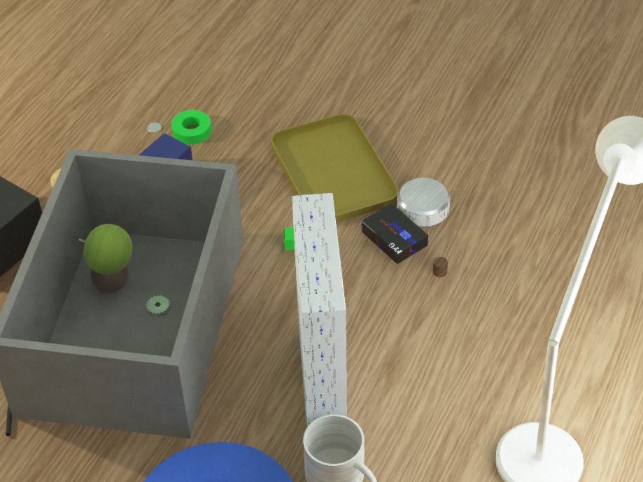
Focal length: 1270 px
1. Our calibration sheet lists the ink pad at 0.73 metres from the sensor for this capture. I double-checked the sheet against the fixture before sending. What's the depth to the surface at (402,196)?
2.05 metres.
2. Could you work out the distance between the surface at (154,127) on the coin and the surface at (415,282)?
The distance is about 0.57 metres.
